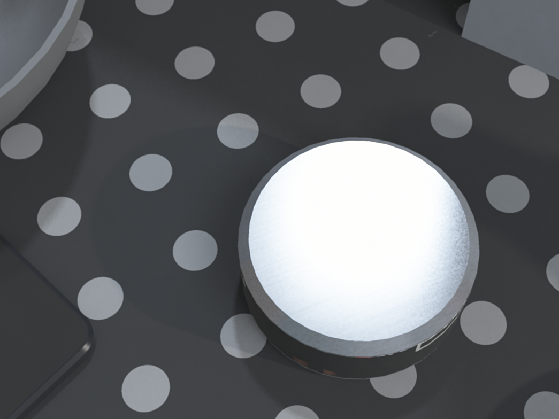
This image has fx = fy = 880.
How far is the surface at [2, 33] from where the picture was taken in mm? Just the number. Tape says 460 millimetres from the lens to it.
460
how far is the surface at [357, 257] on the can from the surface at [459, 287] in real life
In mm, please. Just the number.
43
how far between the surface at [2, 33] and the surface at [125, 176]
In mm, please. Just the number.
108
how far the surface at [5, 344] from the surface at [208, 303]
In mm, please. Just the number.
89
